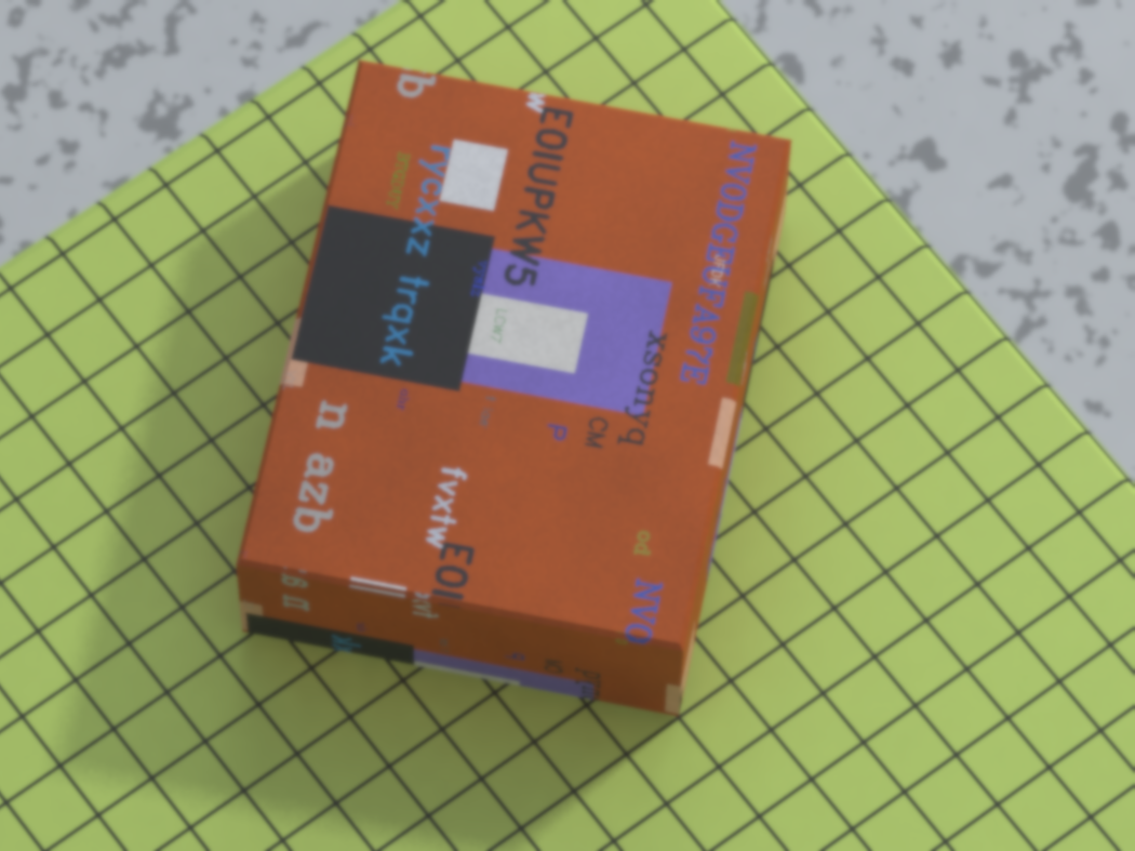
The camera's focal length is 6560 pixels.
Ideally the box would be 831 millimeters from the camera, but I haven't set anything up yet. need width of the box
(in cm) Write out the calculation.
Depth ~ 96.8 cm
Edge pixels: (291, 338), (737, 432)
Span in pixels = sqrt((737 - 291)**2 + (432 - 338)**2) = 456 px
Actual span = depth * span in pixels / focal length = 96.8 * 456 / 6560 = 6.7 cm
